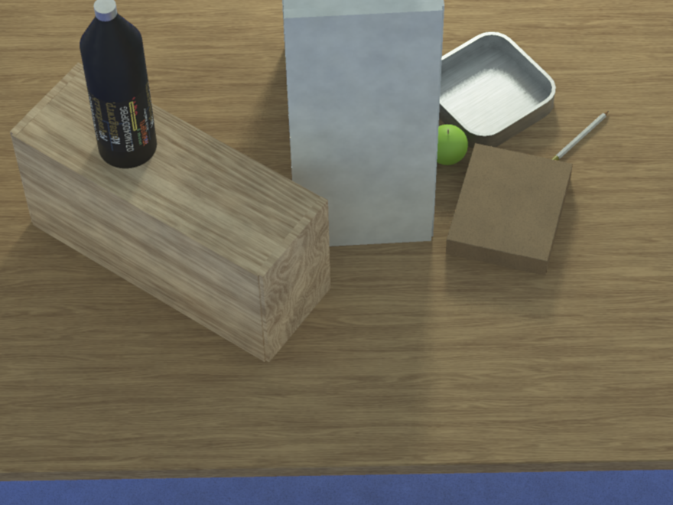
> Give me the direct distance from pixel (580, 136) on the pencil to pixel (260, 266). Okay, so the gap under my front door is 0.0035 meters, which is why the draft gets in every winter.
0.69 meters.
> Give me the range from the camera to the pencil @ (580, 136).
3.21 meters.
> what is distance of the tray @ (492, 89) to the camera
3.27 meters.
